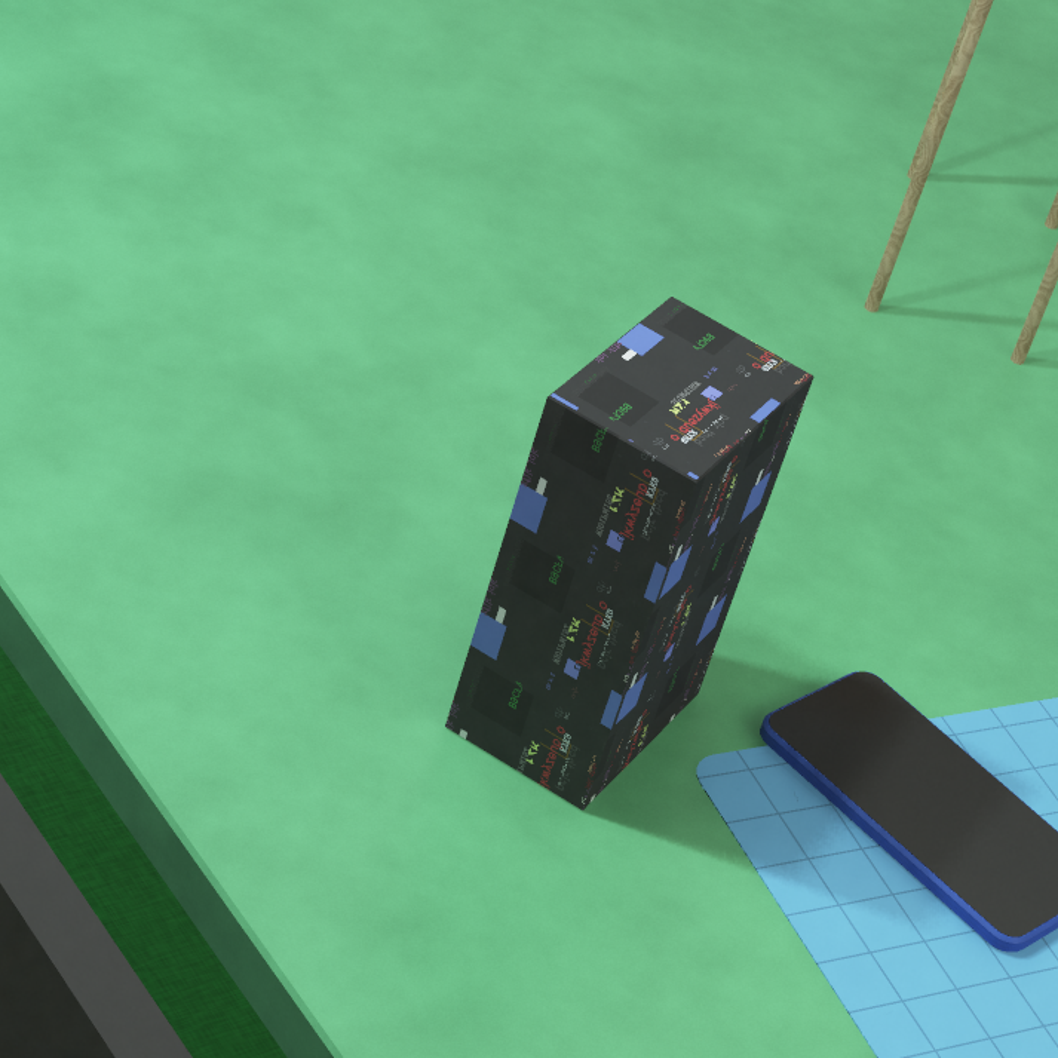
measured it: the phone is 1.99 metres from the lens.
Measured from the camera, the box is 1.83 metres away.
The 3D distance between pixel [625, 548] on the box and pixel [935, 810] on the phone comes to 0.28 metres.
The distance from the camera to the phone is 1.99 metres.
